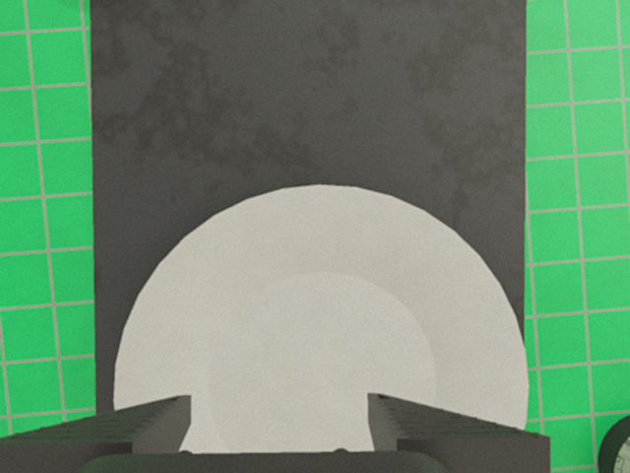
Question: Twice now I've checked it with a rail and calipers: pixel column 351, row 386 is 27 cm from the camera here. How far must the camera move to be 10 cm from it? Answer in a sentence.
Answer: It works out to 17 cm.

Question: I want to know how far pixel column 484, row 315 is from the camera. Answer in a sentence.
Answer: That's 26 cm.

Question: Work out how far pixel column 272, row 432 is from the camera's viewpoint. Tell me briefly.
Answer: 27 cm.

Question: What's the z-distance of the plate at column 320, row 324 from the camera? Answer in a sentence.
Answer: The depth is 27 cm.

